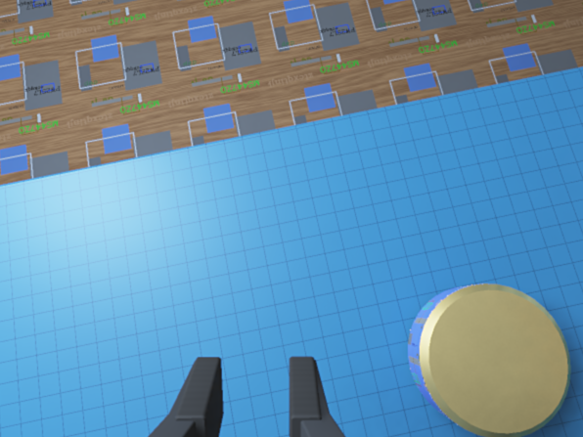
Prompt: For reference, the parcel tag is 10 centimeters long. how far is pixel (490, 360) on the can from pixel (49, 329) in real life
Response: 27.6 centimeters

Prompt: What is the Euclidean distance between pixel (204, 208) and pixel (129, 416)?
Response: 14.2 centimeters

